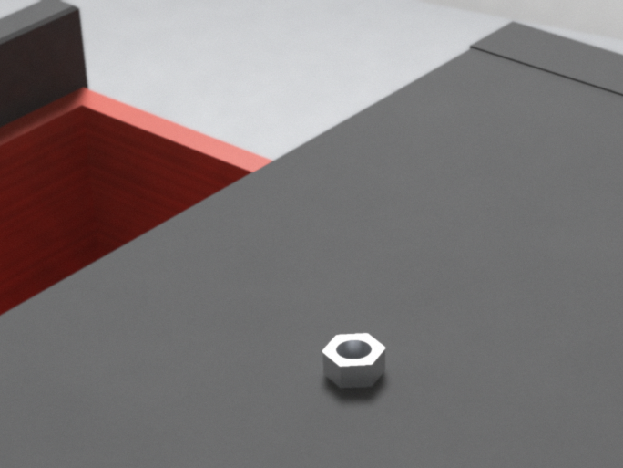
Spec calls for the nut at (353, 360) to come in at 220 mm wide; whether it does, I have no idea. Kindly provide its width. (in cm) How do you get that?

Distance from the camera: about 33.2 cm
Opposite edges: (324, 362), (385, 359)
Span in pixels = sqrt((385 - 324)^2 + (362 - 359)^2) = 61 px
Focal length: about 1880 px
Physical span = distance from the camera * span in pixels / focal length = 33.2 * 61 / 1880 = 1.1 cm
